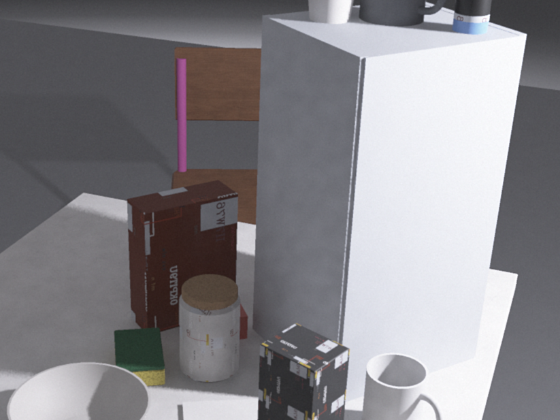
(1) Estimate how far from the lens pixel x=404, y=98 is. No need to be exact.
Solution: Pixel x=404, y=98 has a depth from the camera of 44 inches.
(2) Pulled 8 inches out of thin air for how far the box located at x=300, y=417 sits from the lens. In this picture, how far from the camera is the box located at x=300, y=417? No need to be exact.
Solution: The depth of the box located at x=300, y=417 is 40 inches.
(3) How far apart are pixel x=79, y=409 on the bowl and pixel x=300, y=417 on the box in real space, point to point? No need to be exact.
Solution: A straight line from pixel x=79, y=409 on the bowl to pixel x=300, y=417 on the box would be 14 inches long.
